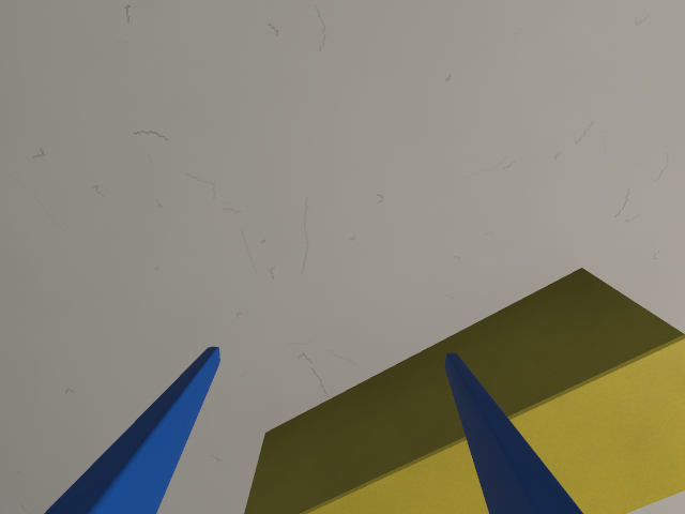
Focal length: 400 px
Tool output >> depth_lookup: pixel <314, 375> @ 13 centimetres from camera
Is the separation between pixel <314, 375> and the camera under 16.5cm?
Yep
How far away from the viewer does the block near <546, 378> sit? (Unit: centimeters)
That's 9cm.
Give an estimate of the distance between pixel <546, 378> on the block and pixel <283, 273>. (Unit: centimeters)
It comes to 7.3cm.
